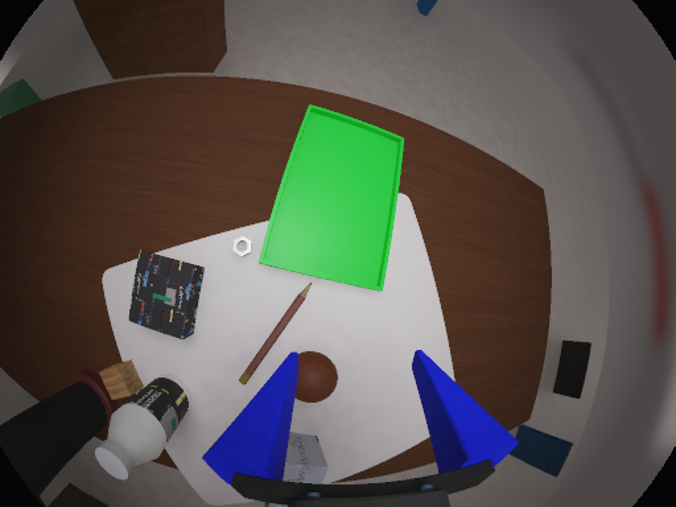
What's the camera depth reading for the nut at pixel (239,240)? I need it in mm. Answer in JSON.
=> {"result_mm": 244}
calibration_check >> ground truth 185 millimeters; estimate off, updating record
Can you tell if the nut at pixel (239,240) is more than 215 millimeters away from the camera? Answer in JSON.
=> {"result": false}
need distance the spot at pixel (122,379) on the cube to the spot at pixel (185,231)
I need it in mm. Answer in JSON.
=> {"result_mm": 143}
